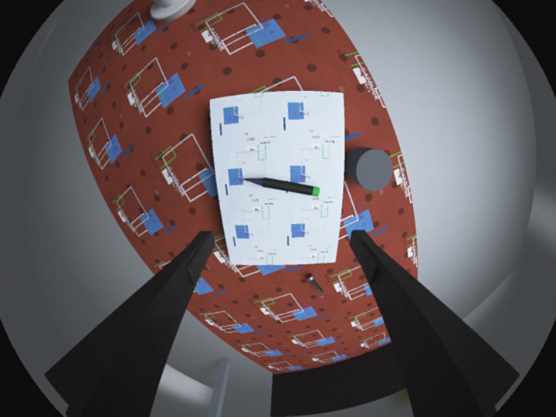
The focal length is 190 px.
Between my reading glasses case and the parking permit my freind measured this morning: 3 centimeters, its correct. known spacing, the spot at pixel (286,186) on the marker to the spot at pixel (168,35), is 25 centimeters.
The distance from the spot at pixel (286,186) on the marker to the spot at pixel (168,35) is 25 centimeters.
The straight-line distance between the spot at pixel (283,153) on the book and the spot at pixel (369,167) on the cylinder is 8 centimeters.
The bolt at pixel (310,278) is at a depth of 24 centimeters.
